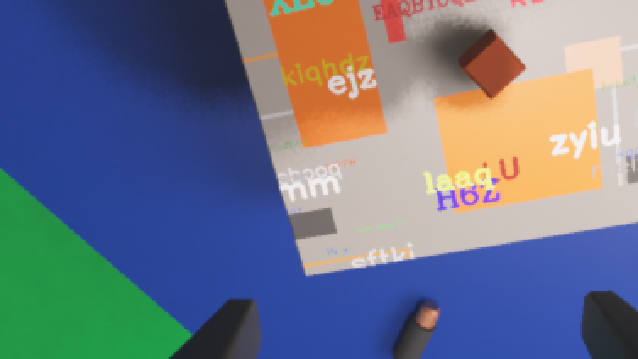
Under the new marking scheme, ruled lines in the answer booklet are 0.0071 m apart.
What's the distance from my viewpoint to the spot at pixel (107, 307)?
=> 1.62 m
